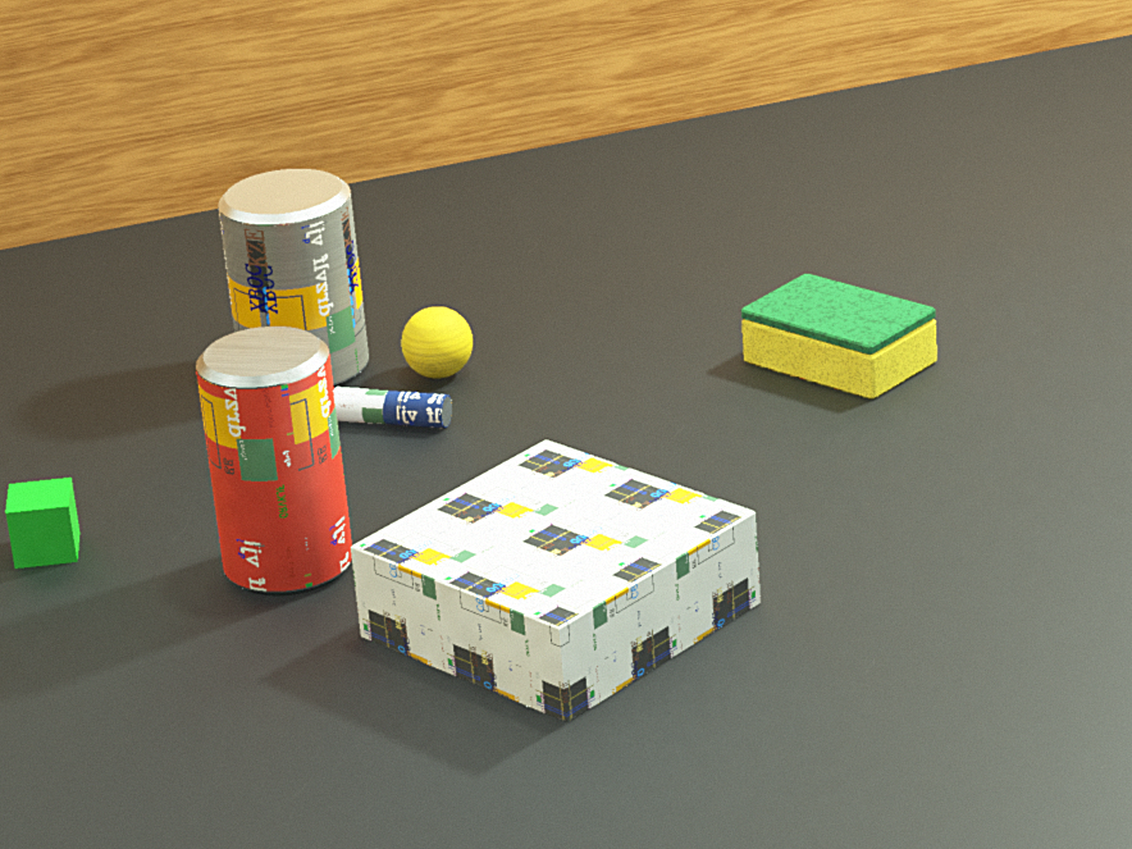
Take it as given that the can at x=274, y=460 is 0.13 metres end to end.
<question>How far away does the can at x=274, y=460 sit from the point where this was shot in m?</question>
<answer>1.65</answer>
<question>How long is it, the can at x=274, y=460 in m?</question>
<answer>0.13</answer>
